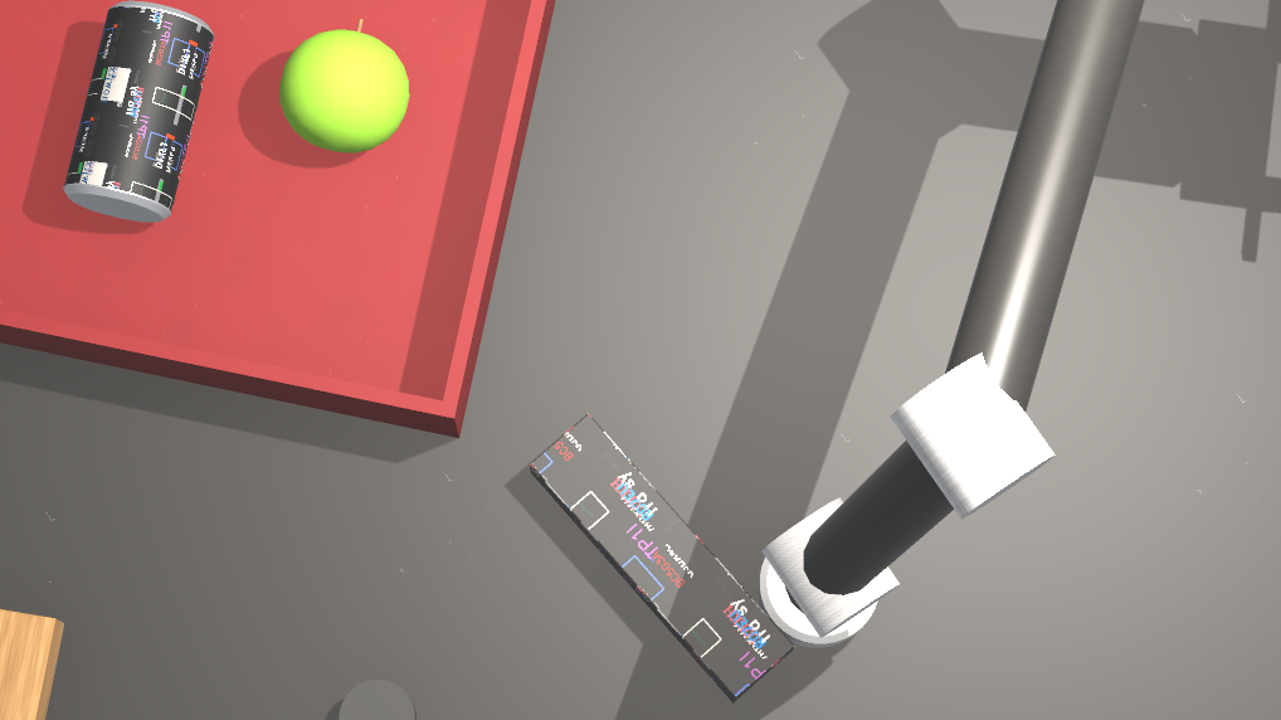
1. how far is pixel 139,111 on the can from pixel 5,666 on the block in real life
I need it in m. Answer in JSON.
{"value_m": 0.34}
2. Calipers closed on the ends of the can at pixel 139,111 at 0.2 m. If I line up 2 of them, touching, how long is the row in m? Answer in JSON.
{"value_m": 0.4}
